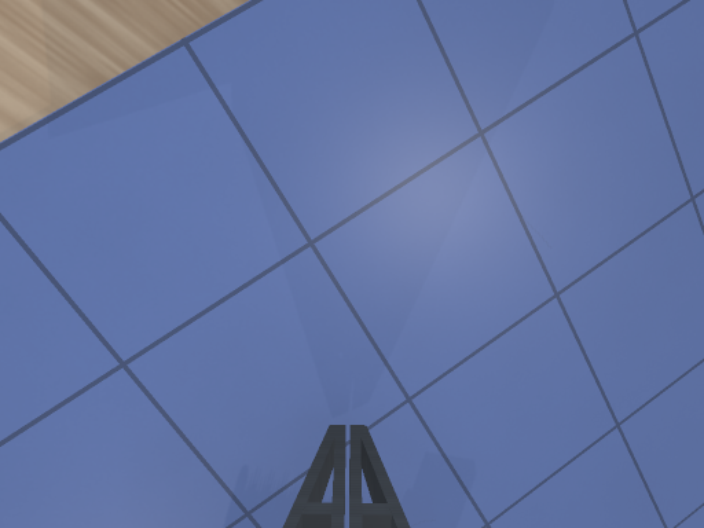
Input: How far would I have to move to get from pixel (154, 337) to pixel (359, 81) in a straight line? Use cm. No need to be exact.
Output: 7
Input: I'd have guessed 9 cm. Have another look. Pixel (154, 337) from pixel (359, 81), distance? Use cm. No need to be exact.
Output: 7
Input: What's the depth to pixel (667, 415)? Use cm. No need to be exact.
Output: 15
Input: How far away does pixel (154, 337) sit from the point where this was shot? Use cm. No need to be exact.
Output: 10
